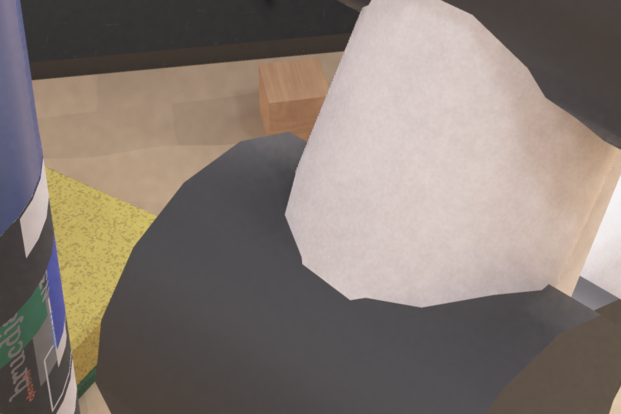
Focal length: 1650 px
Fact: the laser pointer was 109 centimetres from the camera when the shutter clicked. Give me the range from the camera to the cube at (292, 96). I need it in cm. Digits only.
63

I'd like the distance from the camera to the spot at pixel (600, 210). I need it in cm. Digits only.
37

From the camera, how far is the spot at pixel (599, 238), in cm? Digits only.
44.9

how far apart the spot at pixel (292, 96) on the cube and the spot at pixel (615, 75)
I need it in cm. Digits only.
35.9

